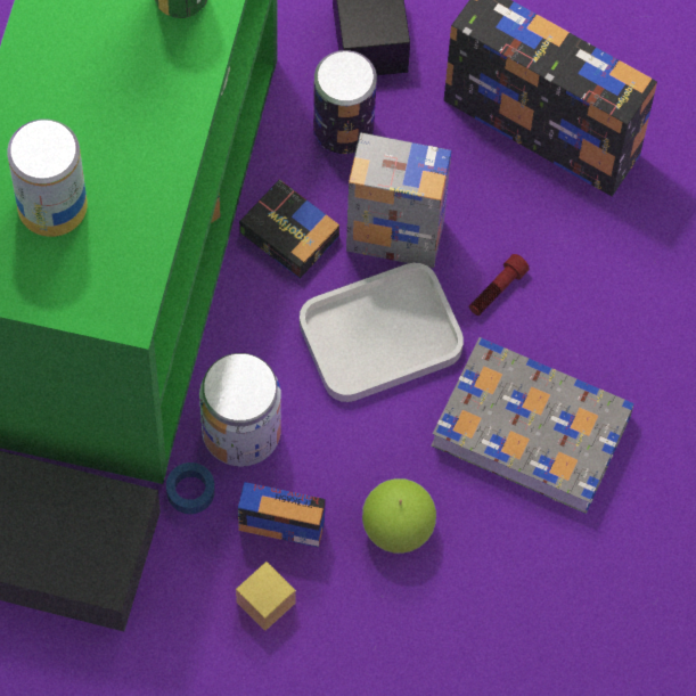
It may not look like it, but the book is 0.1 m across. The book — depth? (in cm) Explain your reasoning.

True size = 10.0 cm (as stated)
Opposite edges: (508, 478), (555, 371)
Apparent size = sqrt((555 - 508)^2 + (478 - 371)^2) = 117 px
Focal length ≈ 3050 px
Depth = focal length * true size / apparent size = 3050 * 10.0 / 117 = 260.7 cm
